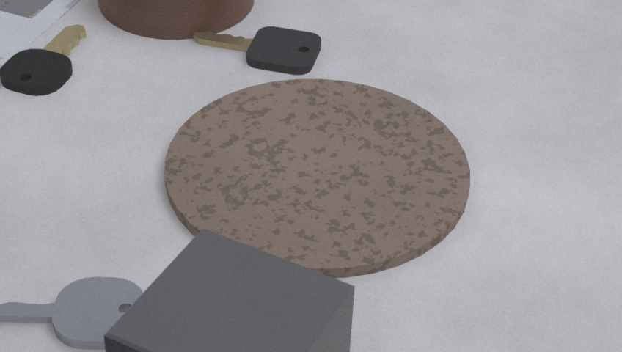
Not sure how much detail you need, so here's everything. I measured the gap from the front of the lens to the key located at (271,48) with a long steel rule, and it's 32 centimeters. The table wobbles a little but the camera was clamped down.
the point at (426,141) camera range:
29 centimeters.
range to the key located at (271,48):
32 centimeters.
